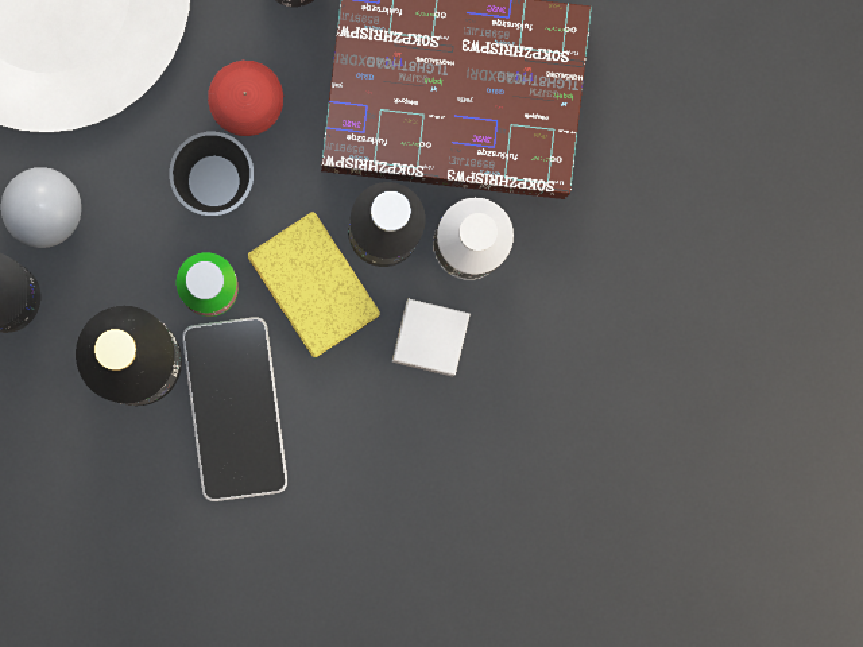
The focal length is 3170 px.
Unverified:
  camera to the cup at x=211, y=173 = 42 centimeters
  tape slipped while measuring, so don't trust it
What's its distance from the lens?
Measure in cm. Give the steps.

True size ≈ 6.8 cm
Edge pixels: (170, 173), (252, 173)
Size in pixels = 252 - 170 = 82 px
Distance = focal length · true size / size in pixels = 3170 · 6.8 / 82 = 262.9 cm
